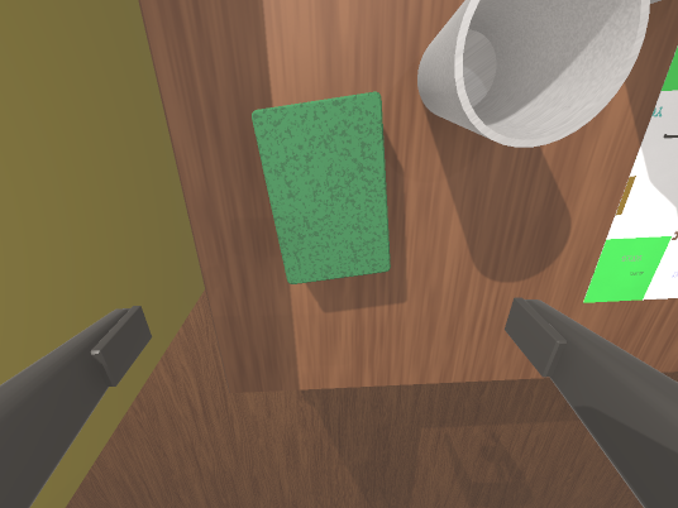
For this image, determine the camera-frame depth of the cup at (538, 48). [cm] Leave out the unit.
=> 16
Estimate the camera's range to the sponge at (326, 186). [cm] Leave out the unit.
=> 18
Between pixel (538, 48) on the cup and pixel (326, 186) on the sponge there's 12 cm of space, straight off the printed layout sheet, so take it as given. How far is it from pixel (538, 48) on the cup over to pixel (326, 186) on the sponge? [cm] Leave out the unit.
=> 12
